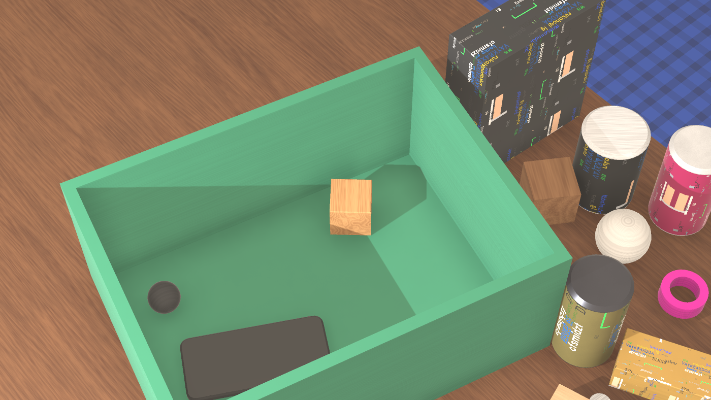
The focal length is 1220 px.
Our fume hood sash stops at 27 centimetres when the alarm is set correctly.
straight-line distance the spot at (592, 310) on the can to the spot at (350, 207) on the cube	29.6 centimetres.
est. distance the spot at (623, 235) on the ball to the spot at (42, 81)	72 centimetres.
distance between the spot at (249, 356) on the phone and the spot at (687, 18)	176.5 centimetres.
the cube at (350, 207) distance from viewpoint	132 centimetres.
